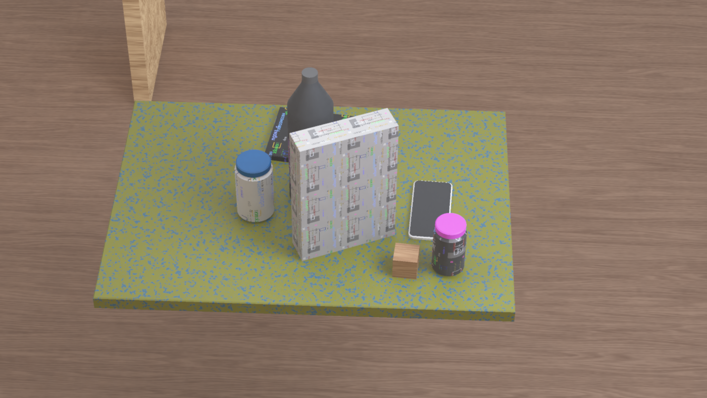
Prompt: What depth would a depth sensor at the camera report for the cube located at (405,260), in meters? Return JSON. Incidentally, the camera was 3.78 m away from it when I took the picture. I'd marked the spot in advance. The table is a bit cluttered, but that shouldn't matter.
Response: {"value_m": 3.78}

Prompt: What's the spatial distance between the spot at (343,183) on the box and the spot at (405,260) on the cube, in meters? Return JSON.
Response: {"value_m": 0.24}

